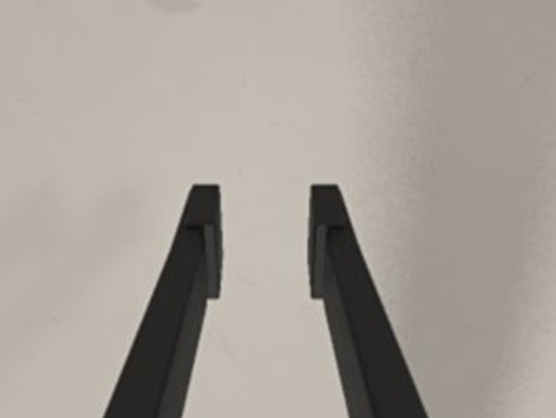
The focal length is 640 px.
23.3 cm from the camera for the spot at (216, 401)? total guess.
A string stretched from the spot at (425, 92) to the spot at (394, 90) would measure 1.1 cm.
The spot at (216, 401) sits 31 cm from the camera.
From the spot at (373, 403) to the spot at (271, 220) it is 15 cm.
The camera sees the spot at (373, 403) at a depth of 10.1 cm.
